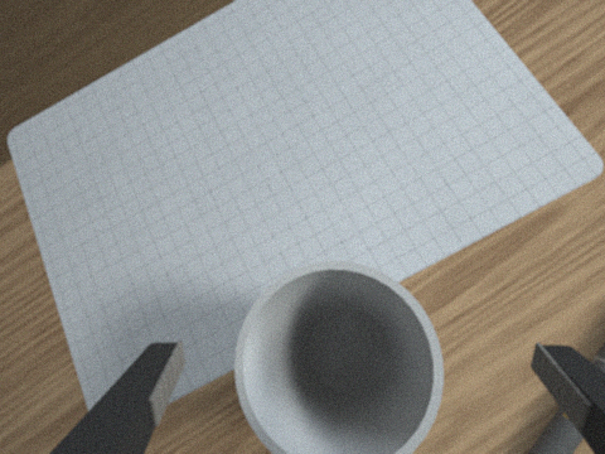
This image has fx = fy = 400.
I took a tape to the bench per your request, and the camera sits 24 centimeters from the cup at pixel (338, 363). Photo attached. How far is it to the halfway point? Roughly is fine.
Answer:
Going by the figure you gave, it's 12 centimeters.
